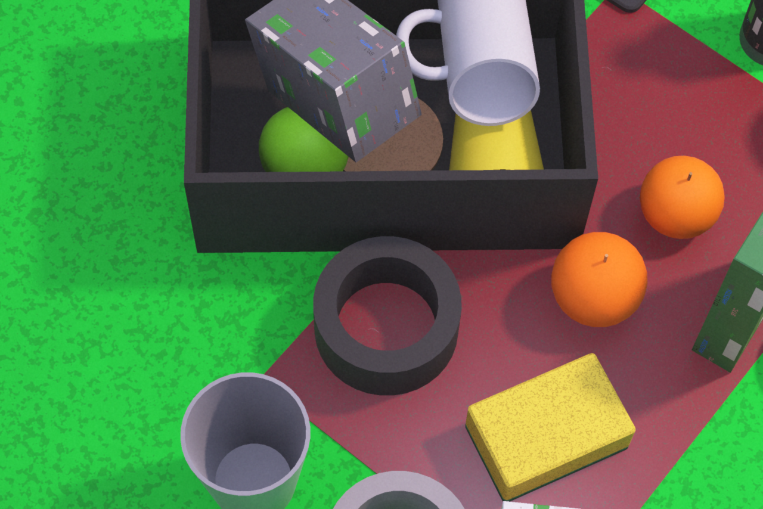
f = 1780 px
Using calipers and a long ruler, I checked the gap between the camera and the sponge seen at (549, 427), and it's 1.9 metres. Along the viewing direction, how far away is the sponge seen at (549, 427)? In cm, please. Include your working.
Distance from the camera ~ 190.0 cm (given)
There's nothing to calculate: the depth is 190.0 cm.
